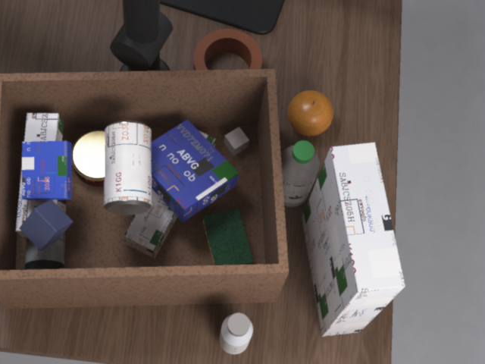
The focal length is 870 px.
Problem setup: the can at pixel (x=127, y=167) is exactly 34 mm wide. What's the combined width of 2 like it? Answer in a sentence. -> It works out to 68 mm.
